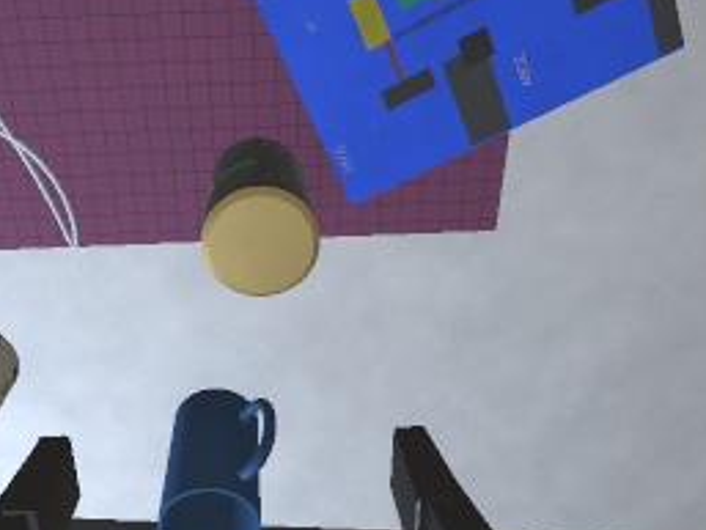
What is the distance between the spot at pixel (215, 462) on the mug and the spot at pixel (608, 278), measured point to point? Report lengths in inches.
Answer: 13.4 in
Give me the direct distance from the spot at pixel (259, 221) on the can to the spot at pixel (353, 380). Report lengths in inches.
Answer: 9.6 in
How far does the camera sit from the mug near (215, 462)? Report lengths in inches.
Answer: 16.7 in
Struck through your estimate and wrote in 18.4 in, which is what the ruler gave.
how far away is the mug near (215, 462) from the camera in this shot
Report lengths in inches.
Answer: 18.4 in
